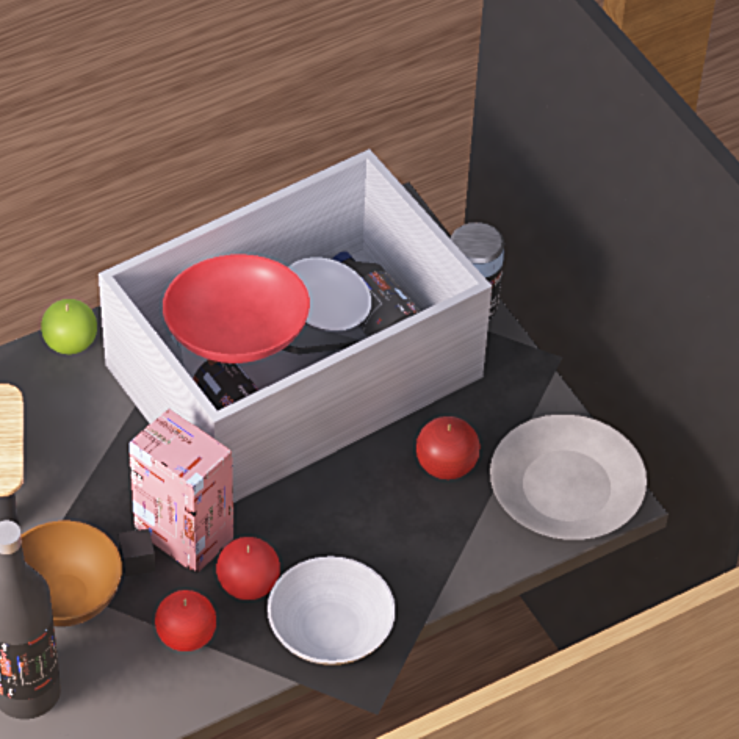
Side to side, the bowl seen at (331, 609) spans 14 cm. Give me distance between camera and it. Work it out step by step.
Real size ≈ 14.0 cm (your figure)
Endpoints: (268, 611), (393, 611)
Size in pixels = 393 − 268 = 125 px
Focal length ≈ 2630 px
Distance = focal length × real size ÷ size in pixels = 2630 × 14.0 ÷ 125 = 294.6 cm
